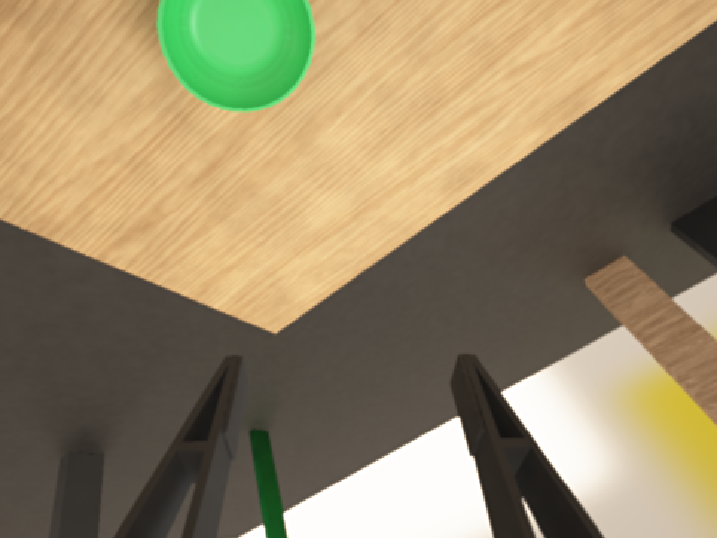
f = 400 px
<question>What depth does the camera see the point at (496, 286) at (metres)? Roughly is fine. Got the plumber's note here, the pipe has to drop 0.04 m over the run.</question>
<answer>around 2.56 m</answer>
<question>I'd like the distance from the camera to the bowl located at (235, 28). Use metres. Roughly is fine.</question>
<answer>around 0.29 m</answer>
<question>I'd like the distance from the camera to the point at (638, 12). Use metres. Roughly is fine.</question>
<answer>around 0.41 m</answer>
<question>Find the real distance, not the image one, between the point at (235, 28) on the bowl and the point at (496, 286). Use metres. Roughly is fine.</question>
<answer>around 2.48 m</answer>
